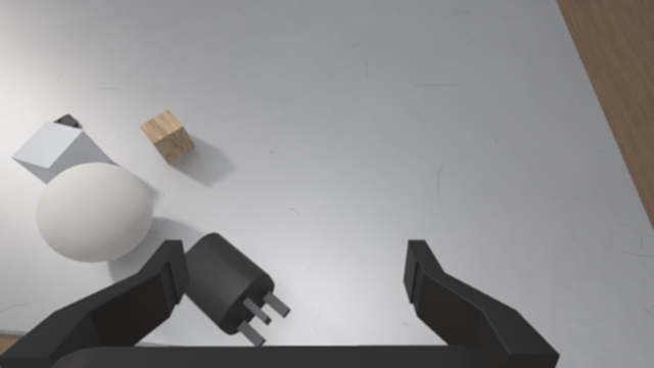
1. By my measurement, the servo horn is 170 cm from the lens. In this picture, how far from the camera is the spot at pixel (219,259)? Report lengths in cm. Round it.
22 cm.
